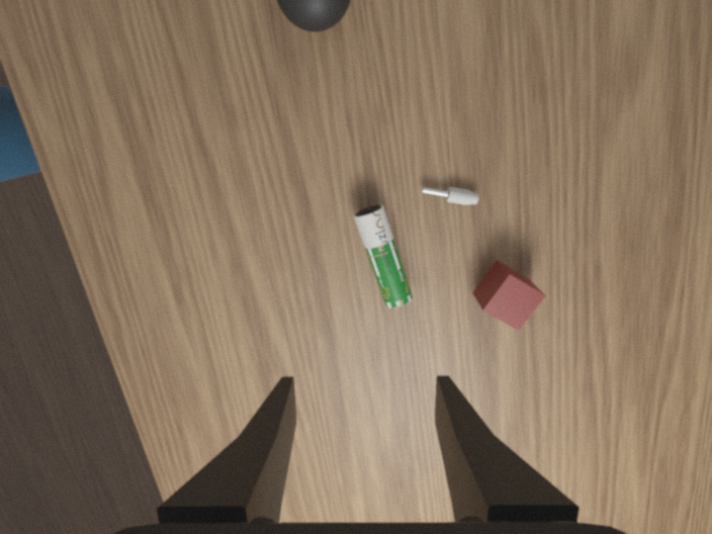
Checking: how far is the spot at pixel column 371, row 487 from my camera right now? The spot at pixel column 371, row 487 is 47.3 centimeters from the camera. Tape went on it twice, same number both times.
47.3 centimeters

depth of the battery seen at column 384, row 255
36.7 centimeters

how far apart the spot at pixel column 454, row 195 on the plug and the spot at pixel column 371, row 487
29.7 centimeters

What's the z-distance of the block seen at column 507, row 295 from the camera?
36.7 centimeters

